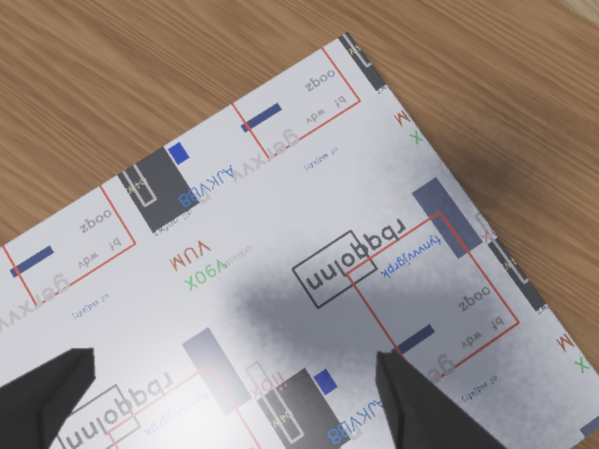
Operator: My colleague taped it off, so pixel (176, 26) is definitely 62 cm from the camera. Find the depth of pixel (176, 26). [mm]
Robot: 620 mm
